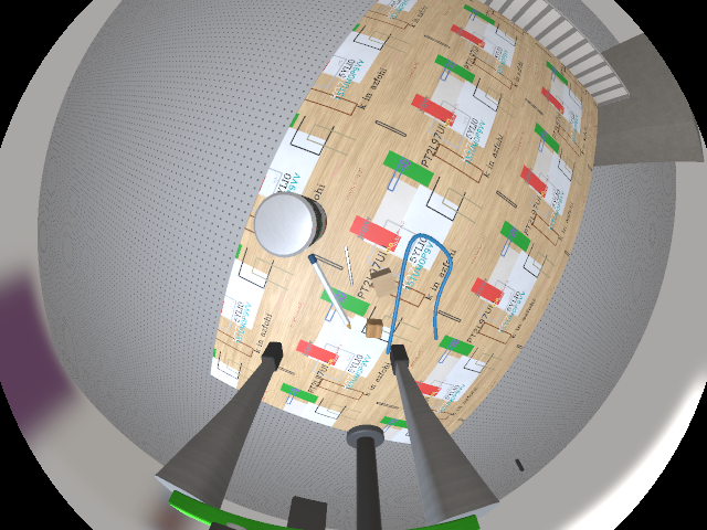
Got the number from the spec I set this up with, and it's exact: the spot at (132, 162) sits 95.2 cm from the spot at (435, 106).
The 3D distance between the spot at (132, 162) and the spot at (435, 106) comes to 95.2 cm.
